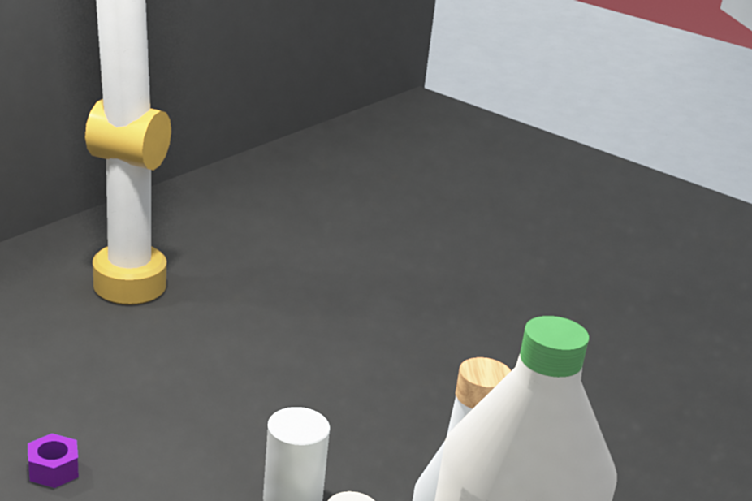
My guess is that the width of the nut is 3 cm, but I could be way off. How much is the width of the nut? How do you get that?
Depth ≈ 93.4 cm
Edges: (28, 462), (77, 459)
Span in the image = √((77 − 28)² + (462 − 459)²) = 49 px
Focal length ≈ 1190 px
Actual span = depth × span in the image / focal length = 93.4 × 49 / 1190 = 3.8 cm
